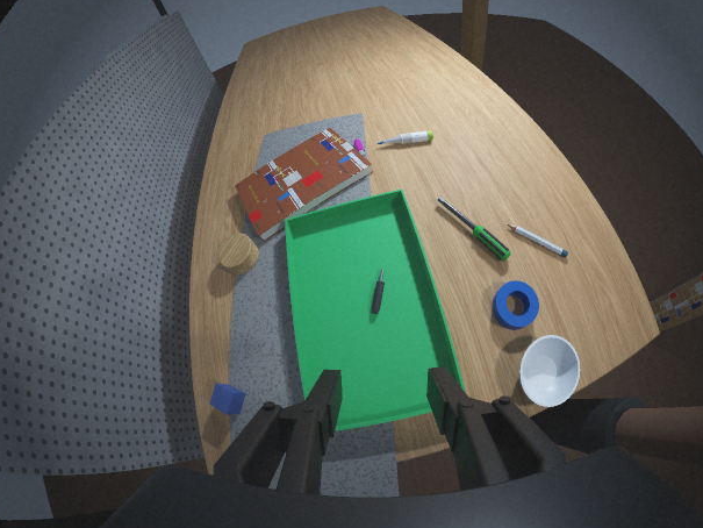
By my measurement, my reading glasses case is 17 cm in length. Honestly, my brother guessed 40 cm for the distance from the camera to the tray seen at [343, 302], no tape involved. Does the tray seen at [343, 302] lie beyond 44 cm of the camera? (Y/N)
N.
